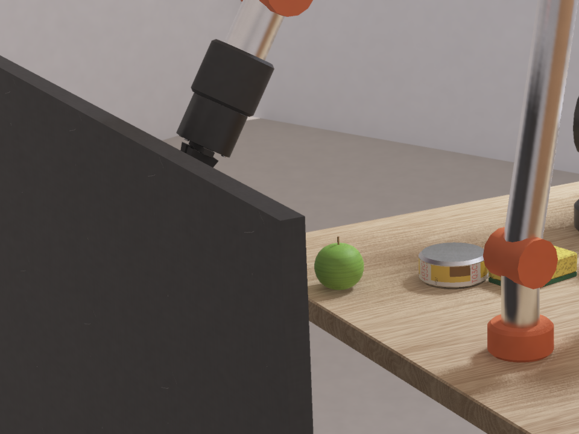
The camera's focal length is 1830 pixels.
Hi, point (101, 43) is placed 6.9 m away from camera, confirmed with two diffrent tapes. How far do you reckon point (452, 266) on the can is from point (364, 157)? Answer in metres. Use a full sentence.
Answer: Point (452, 266) on the can and point (364, 157) are 4.55 m apart.
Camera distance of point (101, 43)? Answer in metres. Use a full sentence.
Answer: Seen from the camera, point (101, 43) lies at a depth of 6.9 m.
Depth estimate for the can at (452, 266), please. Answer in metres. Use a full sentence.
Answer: The distance between the lens and the can at (452, 266) is 2.32 m.
